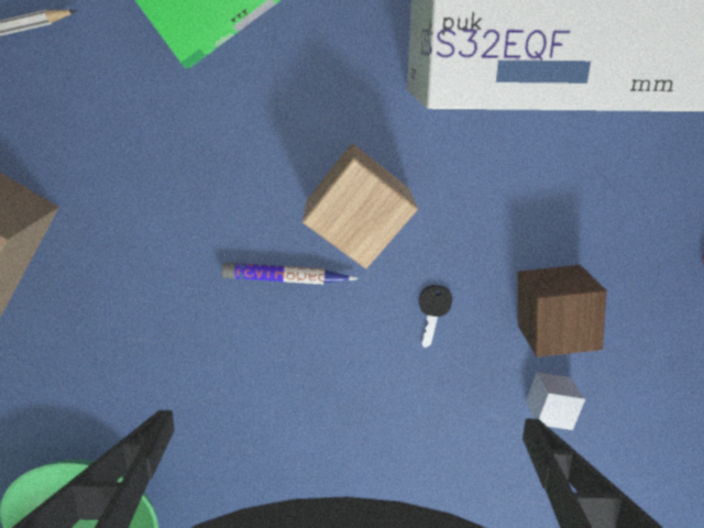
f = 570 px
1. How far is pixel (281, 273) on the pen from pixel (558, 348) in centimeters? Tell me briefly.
Estimated: 19 centimeters.
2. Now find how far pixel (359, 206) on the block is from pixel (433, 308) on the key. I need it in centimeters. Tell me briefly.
11 centimeters
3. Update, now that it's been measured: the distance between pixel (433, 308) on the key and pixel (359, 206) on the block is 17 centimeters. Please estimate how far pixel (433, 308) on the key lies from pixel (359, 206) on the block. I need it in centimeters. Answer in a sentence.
No need to estimate: it's 17 centimeters.
